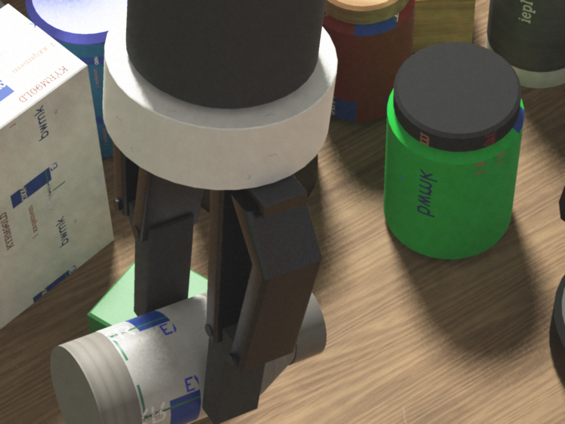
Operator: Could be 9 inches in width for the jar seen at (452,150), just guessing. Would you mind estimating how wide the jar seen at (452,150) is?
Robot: Approx. 2.9 inches
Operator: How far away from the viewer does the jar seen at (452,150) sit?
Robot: Approx. 39.5 inches
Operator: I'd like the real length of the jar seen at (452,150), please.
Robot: Approx. 5 inches
